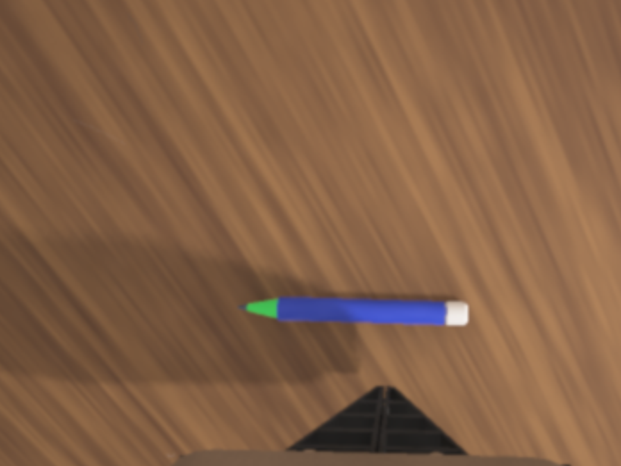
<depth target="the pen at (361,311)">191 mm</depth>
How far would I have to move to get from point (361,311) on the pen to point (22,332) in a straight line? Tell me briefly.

Straight line: 152 mm.

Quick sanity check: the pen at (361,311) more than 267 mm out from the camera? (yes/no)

No.

